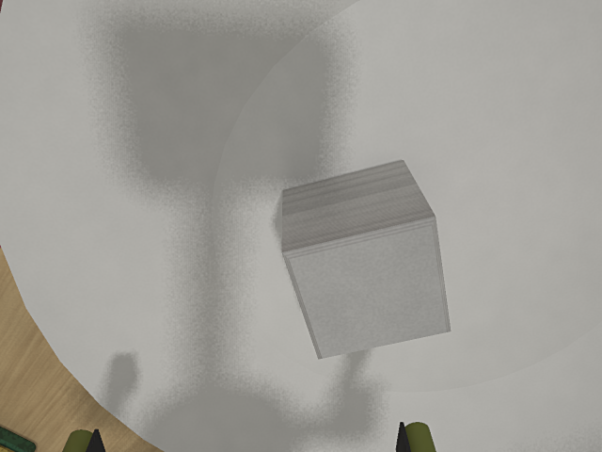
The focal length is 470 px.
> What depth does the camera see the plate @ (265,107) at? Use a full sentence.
Along the camera's viewing axis, the plate @ (265,107) is 124 millimetres out.
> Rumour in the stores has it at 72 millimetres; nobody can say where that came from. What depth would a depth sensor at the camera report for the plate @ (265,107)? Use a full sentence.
The plate @ (265,107) sits 124 millimetres from the camera.
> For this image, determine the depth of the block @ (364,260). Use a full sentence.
The block @ (364,260) sits 107 millimetres from the camera.
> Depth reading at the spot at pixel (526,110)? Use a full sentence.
In camera coordinates, the spot at pixel (526,110) has a depth of 126 millimetres.
